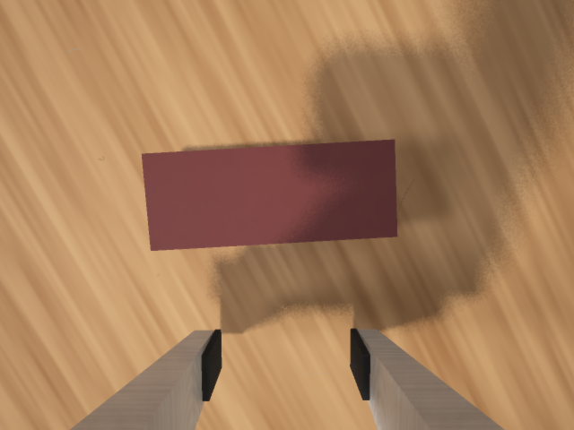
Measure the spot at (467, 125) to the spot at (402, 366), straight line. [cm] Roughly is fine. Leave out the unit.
9
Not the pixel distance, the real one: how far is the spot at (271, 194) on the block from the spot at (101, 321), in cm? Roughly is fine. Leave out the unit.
9
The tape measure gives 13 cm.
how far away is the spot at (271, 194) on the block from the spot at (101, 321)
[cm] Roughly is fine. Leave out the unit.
13
